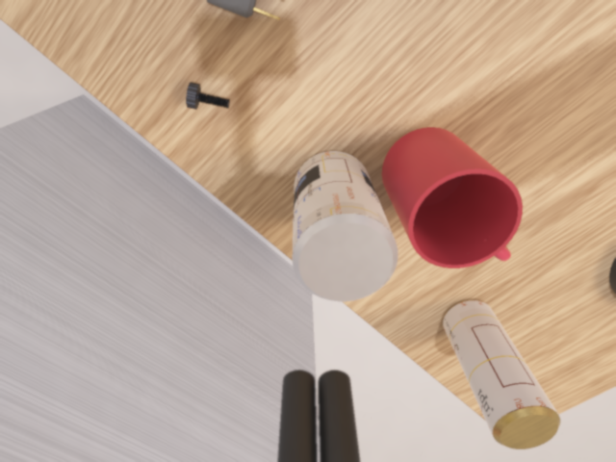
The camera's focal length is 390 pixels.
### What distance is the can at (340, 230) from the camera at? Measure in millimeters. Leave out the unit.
229

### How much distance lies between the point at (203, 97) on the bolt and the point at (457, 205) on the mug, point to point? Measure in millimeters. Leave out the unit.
223

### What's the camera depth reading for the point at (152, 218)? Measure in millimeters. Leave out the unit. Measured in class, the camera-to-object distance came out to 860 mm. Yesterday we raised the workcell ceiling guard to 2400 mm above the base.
860

